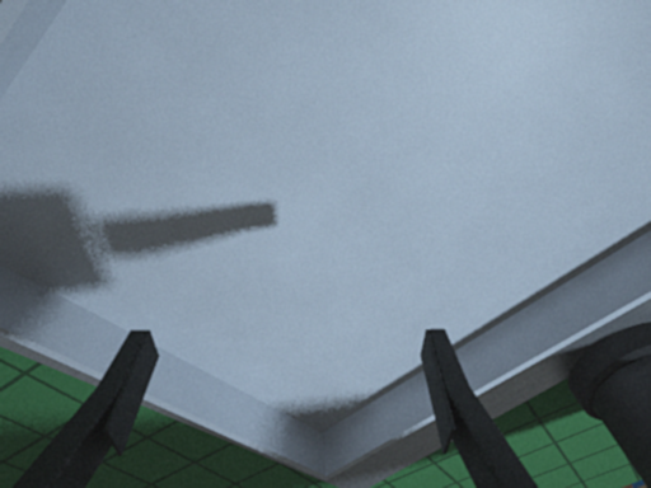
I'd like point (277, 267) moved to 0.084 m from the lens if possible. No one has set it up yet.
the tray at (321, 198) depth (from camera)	0.202 m.
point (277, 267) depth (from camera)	0.223 m.
